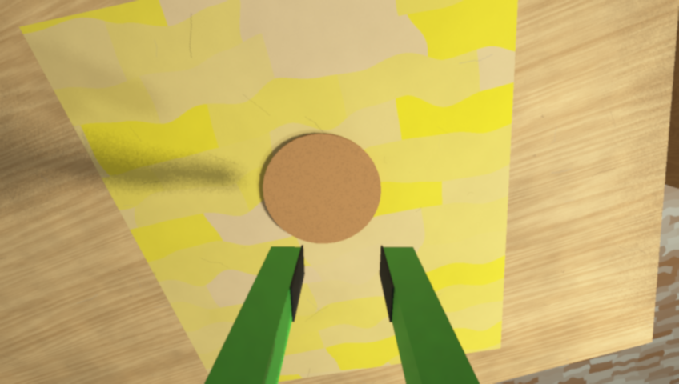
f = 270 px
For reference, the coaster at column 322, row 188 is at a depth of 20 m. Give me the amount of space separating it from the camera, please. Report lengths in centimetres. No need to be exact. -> I think there's been a mix-up: it looks like 20 centimeters, not 20 m.
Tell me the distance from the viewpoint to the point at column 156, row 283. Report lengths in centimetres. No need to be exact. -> 23 centimeters.
